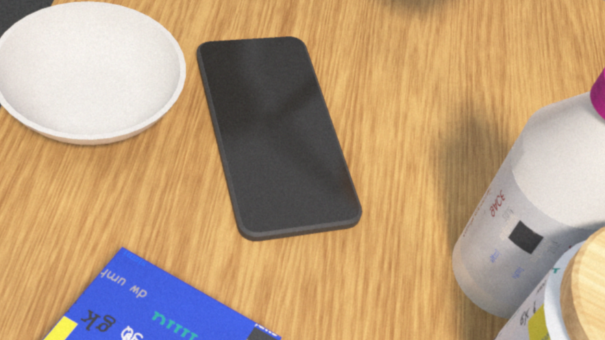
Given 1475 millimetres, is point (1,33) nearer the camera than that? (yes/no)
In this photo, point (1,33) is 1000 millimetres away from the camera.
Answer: Yes
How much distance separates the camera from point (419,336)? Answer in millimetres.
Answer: 305 millimetres
